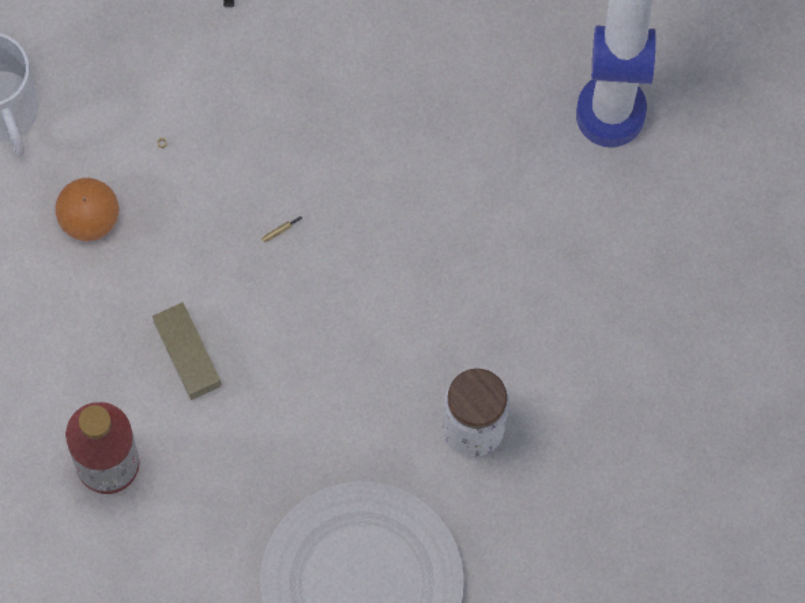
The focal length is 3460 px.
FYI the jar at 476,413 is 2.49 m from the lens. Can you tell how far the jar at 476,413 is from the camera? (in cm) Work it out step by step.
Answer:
Distance = 249.0 cm (as stated)
No estimate is needed, so the answer is 249.0 cm.
